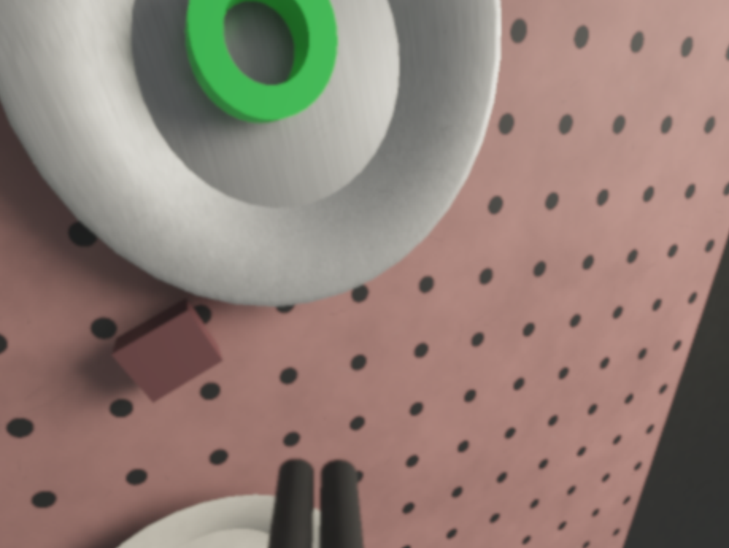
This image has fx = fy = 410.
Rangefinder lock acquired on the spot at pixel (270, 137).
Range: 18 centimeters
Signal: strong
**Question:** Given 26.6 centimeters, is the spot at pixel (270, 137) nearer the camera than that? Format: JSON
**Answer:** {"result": true}

